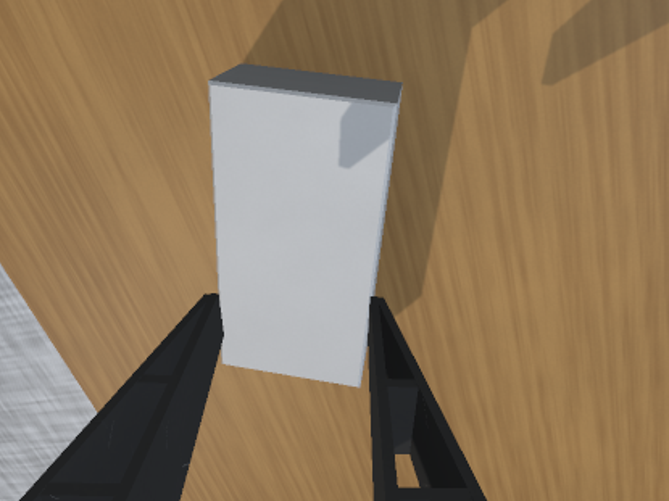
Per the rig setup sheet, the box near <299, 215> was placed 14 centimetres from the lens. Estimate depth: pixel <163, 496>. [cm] The camera is 8.1 centimetres from pixel <163, 496>.
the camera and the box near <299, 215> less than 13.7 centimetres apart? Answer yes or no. no
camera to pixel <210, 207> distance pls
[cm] The depth is 17.5 centimetres.
